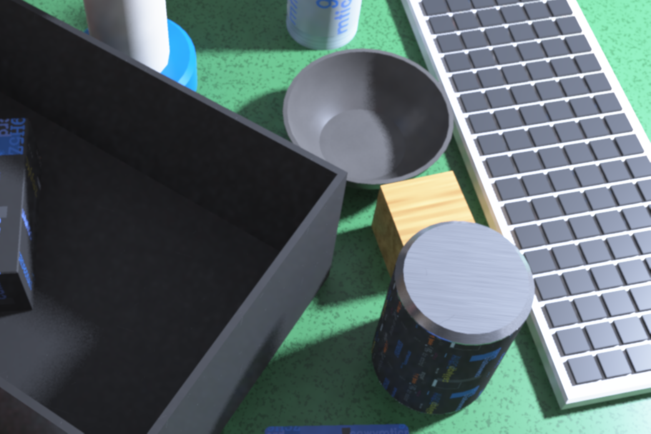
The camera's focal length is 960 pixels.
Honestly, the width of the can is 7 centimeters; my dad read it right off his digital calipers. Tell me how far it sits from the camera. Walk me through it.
Physical size ≈ 7.0 cm, as given
Opposite edges: (390, 282), (506, 351)
Size in the image = √((506 - 390)² + (351 - 282)²) = 135 px
Distance from the camera = focal length · physical size / size in the image = 960 · 7.0 / 135 = 49.8 cm
